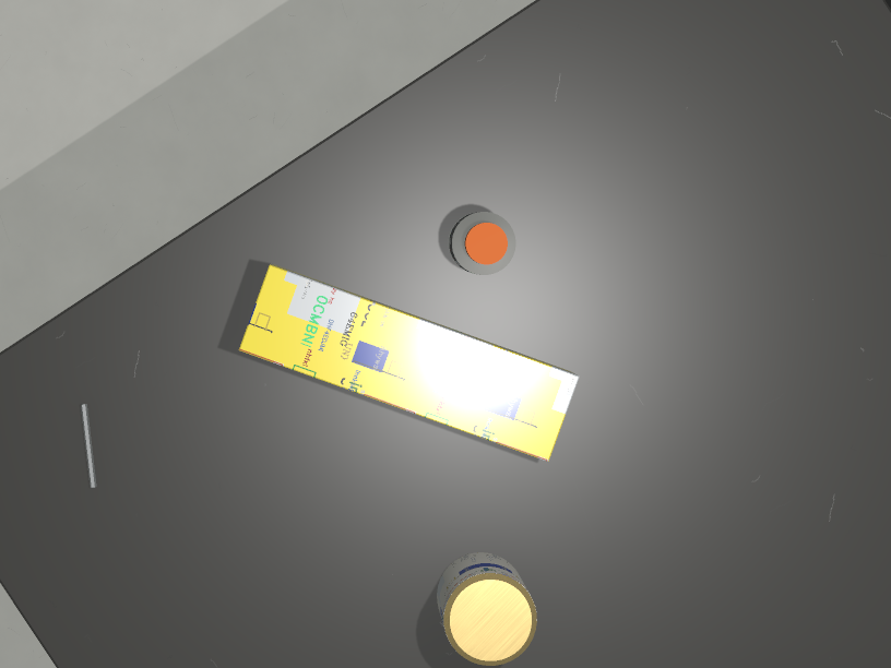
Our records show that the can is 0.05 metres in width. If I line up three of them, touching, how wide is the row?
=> 0.15 metres
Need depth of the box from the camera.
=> 1.43 metres
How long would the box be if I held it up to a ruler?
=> 0.19 metres
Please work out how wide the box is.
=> 0.05 metres
